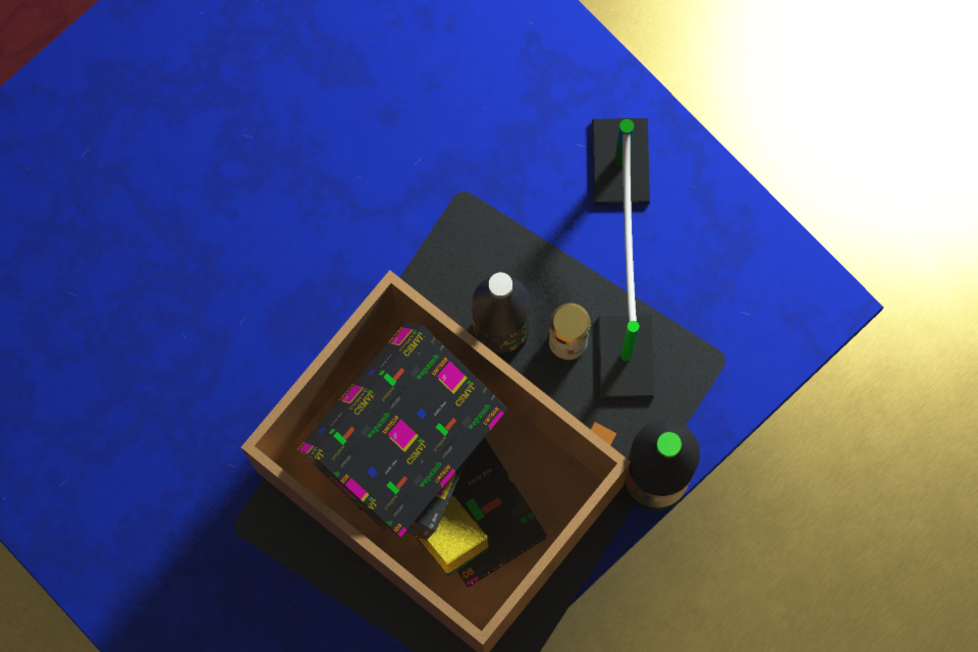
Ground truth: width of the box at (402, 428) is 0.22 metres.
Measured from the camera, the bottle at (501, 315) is 3.28 metres away.
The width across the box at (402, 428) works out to 0.22 metres.
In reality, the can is 0.05 metres wide.
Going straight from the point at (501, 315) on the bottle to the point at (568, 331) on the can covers 0.12 metres.
